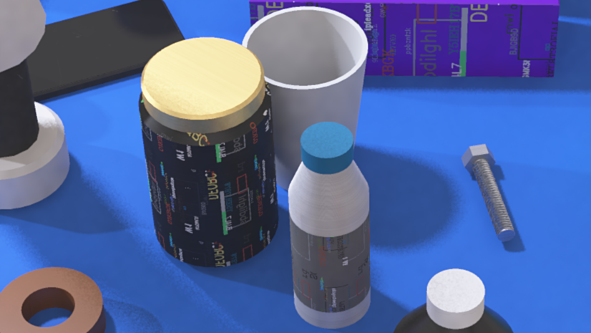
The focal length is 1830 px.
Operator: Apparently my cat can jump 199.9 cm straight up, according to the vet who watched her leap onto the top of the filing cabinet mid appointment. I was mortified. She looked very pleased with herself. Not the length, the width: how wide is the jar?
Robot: 7.7 cm
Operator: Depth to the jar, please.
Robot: 107.8 cm
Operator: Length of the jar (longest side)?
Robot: 14.5 cm
